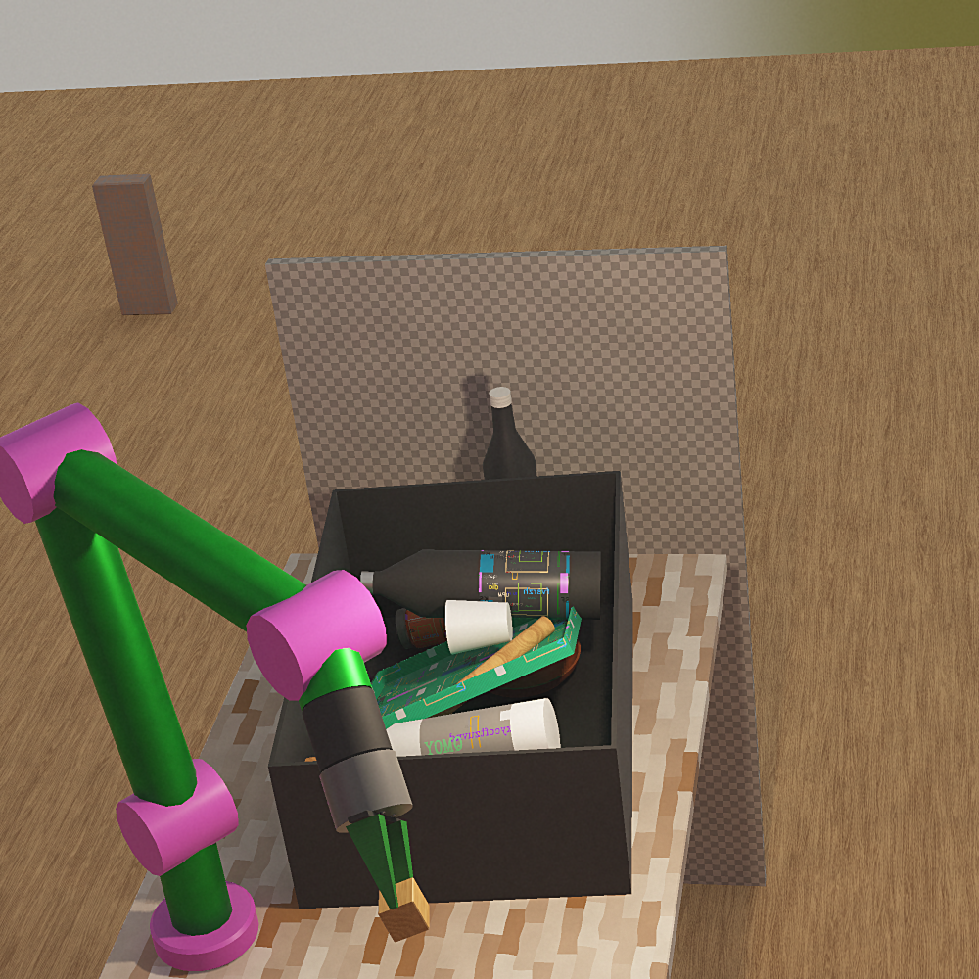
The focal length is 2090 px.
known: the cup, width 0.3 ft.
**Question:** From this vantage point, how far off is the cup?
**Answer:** Along the camera's viewing axis, the cup is 9.6 ft out.

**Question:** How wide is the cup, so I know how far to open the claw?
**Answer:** Width-wise, the cup comes in at 0.3 ft.

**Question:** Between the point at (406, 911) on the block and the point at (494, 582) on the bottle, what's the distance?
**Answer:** From the point at (406, 911) on the block to the point at (494, 582) on the bottle it is 2.8 ft.

